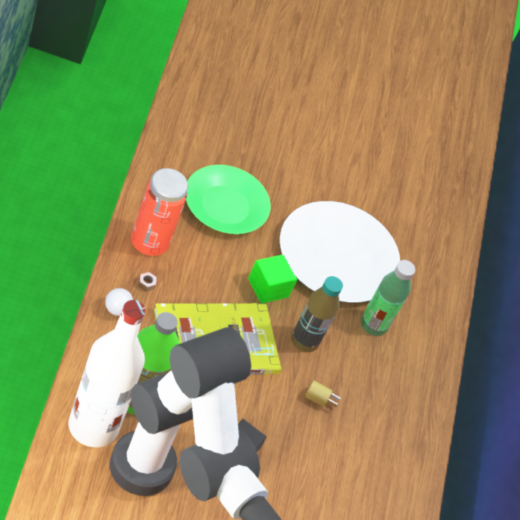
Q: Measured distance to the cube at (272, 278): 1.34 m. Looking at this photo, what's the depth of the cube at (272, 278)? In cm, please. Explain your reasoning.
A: Distance from the camera = 134.0 cm (your figure)
Answer: 134.0 cm
